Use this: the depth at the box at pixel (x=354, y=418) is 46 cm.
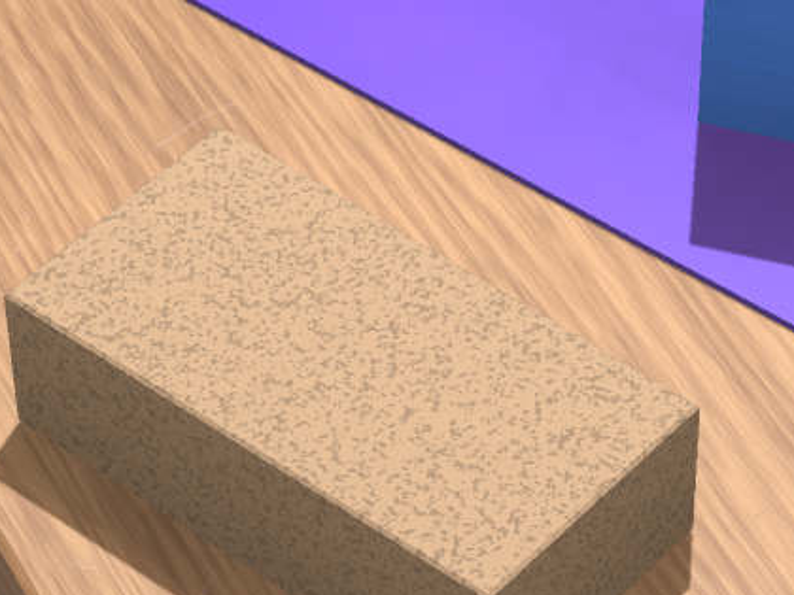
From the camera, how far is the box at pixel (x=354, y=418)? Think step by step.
Depth = 46.0 cm (from the question)
So the depth is 46.0 cm.
